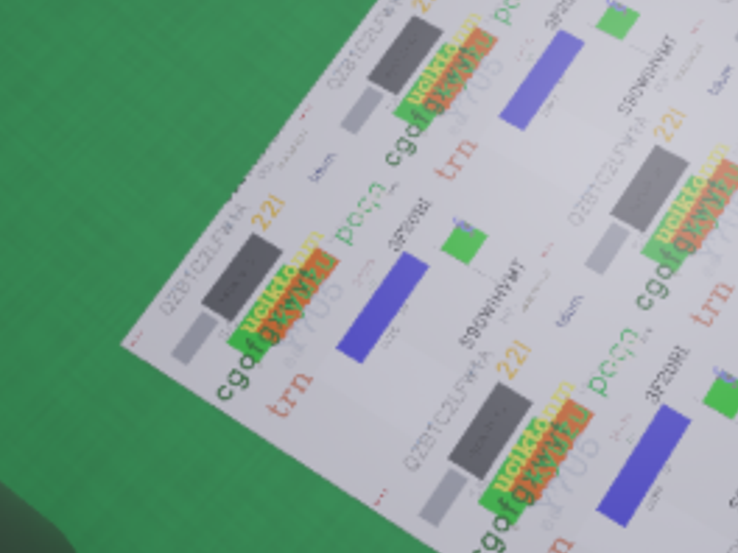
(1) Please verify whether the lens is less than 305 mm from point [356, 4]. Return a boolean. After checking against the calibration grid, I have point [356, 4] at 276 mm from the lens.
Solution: true
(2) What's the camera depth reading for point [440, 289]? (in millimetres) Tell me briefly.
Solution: 245 mm.
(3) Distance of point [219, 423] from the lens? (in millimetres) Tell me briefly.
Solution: It's 240 mm away.
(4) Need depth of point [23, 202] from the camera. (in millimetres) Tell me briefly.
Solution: It's 267 mm away.
